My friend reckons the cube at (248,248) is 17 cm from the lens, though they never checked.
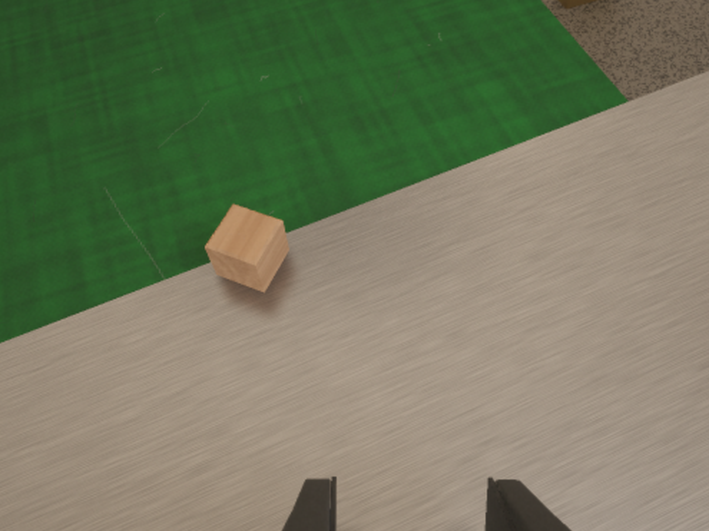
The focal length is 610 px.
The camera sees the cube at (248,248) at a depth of 20 cm.
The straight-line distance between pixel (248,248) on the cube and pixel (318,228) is 4 cm.
